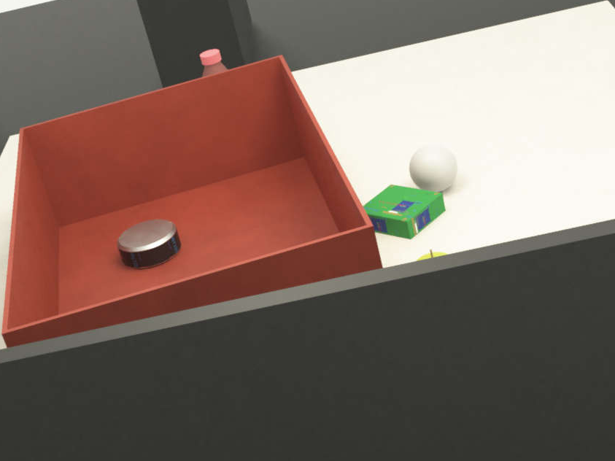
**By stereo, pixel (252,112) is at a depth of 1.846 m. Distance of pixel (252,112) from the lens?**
1.846 m

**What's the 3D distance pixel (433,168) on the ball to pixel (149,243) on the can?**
About 0.398 m

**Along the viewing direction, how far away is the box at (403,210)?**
About 1.612 m

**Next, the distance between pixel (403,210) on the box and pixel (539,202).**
About 0.177 m

